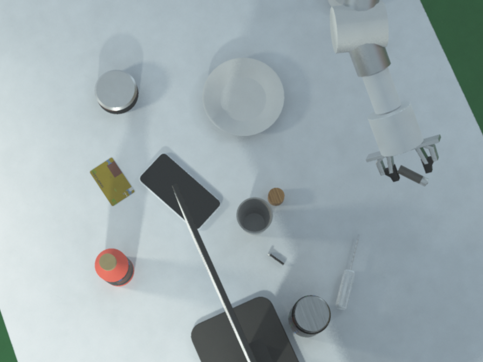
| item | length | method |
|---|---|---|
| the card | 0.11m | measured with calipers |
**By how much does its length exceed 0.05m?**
0.06m

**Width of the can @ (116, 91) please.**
0.11m

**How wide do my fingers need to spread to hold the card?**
0.07m

